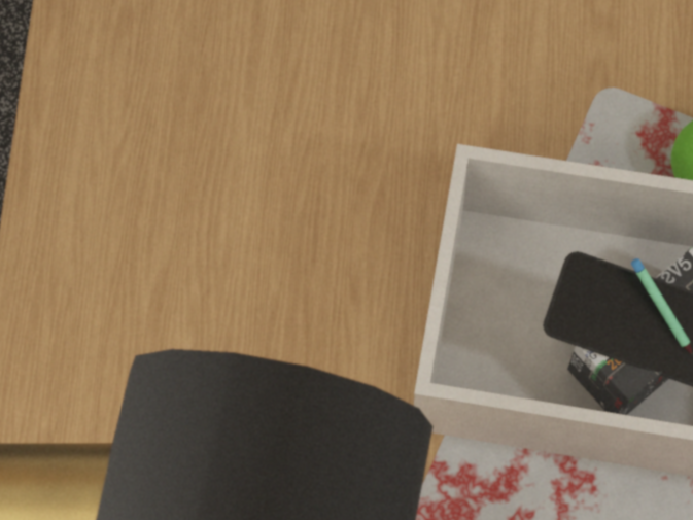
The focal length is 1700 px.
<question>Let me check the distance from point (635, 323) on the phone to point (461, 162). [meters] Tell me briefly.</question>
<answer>It's about 0.18 m.</answer>
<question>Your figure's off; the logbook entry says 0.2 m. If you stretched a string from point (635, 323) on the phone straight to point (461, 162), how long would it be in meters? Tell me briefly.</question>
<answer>It's 0.2 m.</answer>
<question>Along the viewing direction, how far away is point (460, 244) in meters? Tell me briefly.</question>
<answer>1.55 m.</answer>
